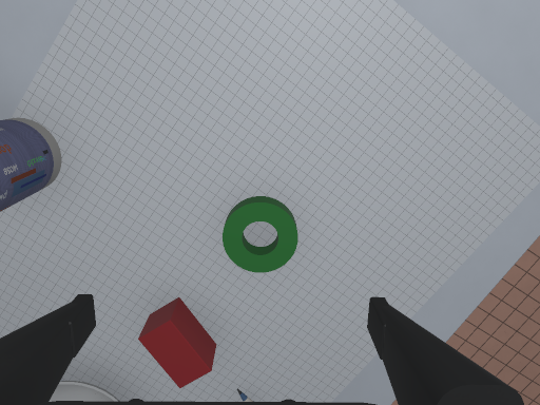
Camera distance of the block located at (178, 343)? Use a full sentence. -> In camera coordinates, the block located at (178, 343) has a depth of 38.9 centimeters.
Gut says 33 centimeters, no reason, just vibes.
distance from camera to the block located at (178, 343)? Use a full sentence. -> In camera coordinates, the block located at (178, 343) has a depth of 38.9 centimeters.
